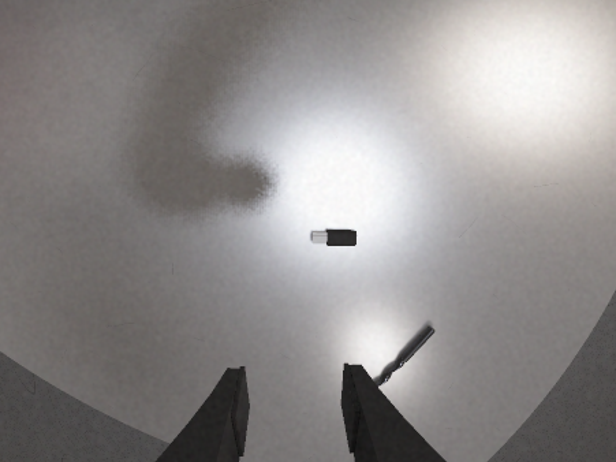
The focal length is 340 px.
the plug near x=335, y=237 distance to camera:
35 cm.
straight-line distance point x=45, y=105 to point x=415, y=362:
56 cm.
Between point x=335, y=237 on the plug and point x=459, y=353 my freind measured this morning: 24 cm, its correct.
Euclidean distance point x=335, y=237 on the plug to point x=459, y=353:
24 cm.
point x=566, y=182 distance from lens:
36 cm.
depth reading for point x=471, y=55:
32 cm.
